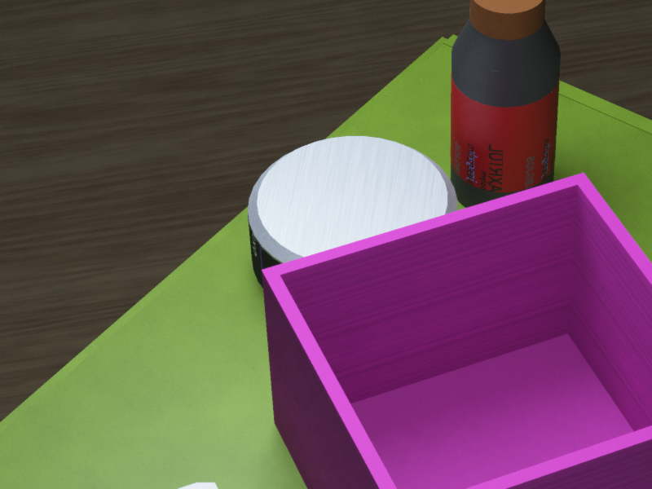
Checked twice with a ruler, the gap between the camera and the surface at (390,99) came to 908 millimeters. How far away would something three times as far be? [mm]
2724 millimeters
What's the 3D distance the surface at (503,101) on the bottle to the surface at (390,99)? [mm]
112 millimeters
